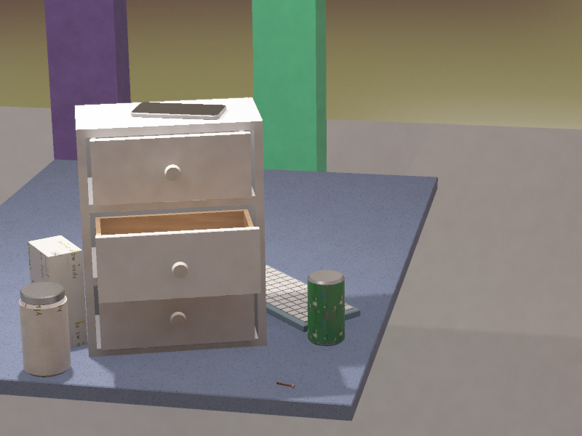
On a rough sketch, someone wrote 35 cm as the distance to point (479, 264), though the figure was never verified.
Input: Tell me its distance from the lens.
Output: Roughly 551 cm.
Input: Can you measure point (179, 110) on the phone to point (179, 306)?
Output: About 34 cm, straight-line.
